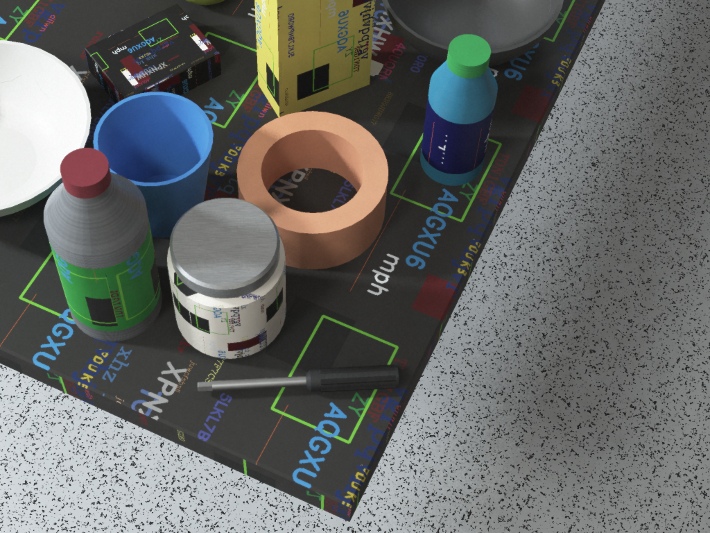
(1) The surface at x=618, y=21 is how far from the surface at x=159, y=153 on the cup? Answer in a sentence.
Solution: A straight line from the surface at x=159, y=153 on the cup to the surface at x=618, y=21 would be 130cm long.
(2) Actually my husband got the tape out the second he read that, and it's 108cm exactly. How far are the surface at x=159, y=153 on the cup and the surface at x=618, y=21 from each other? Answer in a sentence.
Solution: Measured point to point, the surface at x=159, y=153 on the cup and the surface at x=618, y=21 are 108cm apart.
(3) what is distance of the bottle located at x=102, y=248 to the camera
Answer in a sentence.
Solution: The bottle located at x=102, y=248 has a depth from the camera of 69cm.
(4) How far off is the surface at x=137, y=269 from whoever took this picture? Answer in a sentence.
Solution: Seen from the camera, the surface at x=137, y=269 lies at a depth of 72cm.
